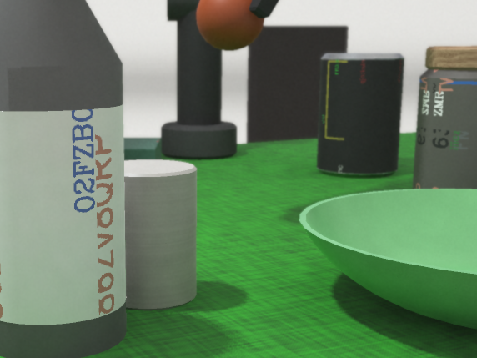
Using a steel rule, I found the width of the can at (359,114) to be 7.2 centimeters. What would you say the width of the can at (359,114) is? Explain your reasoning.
Actual size ≈ 7.2 cm (as stated)
Answer: 7.2 cm
